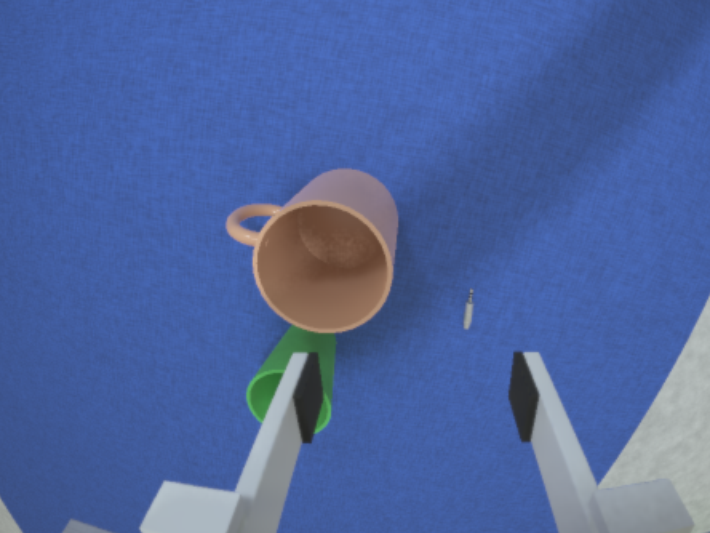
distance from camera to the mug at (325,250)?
387 millimetres
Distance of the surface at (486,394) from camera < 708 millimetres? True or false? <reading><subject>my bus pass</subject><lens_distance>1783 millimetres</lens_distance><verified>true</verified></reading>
True
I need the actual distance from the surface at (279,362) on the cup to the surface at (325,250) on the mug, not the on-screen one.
108 millimetres
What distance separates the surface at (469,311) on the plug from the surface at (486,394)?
110 millimetres
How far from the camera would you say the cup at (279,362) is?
337 millimetres
